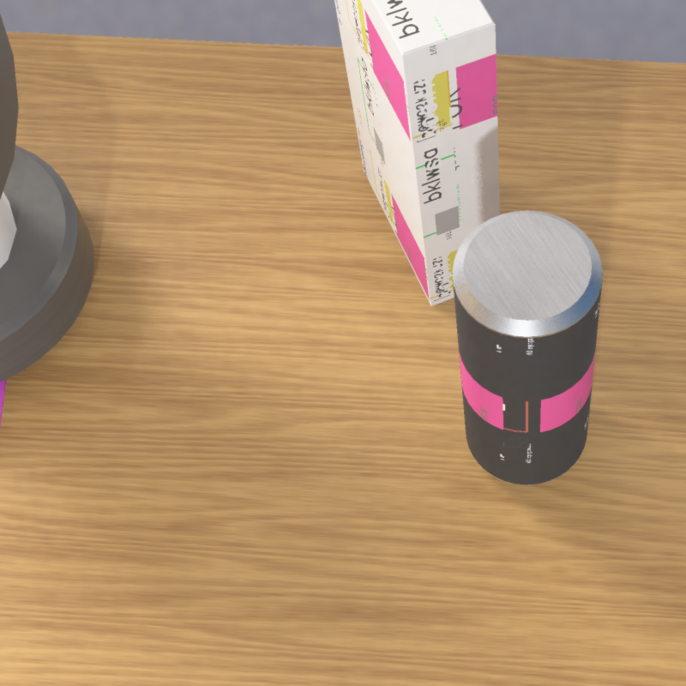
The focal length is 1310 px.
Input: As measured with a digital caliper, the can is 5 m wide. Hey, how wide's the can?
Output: About 5 centimeters, going by the photo. Is 5 m a typo?
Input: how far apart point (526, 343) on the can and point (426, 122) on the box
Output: 10.2 centimeters
